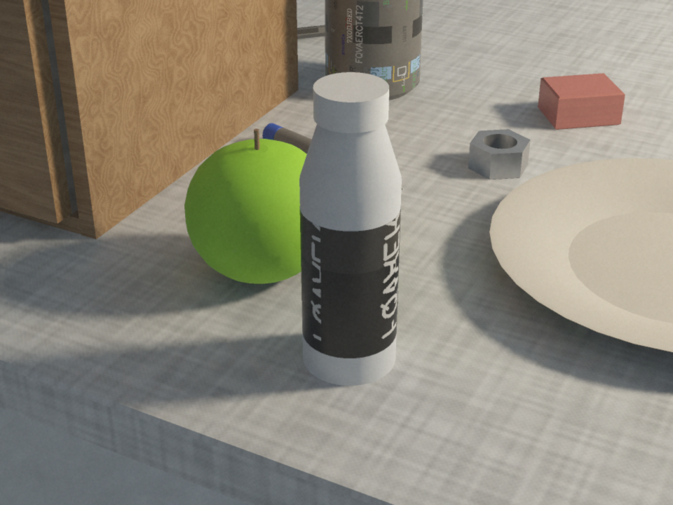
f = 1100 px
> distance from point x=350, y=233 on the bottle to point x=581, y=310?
0.13 metres.
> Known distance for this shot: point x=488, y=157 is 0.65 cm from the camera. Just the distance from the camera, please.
0.65 cm can't be right. It looks like about 0.65 metres.
